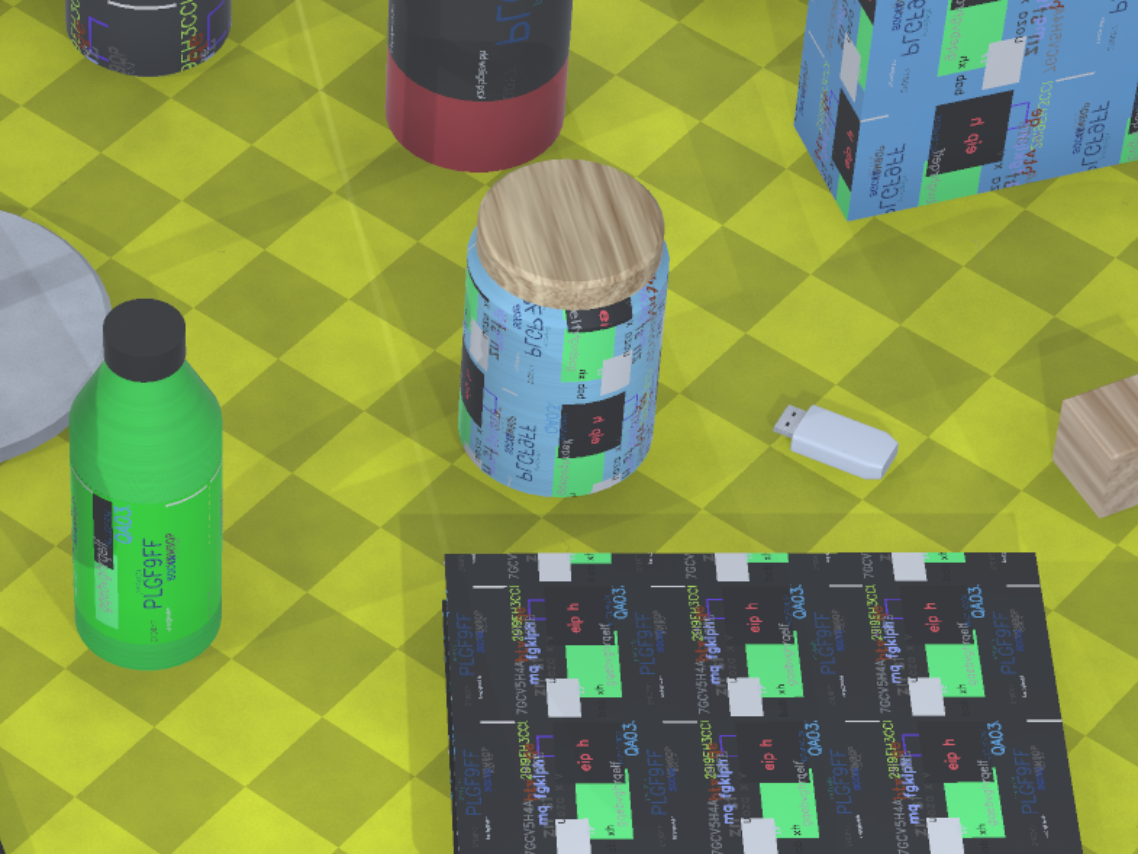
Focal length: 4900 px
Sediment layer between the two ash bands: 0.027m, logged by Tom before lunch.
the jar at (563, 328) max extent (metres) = 0.13
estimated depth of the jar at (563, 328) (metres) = 1.85
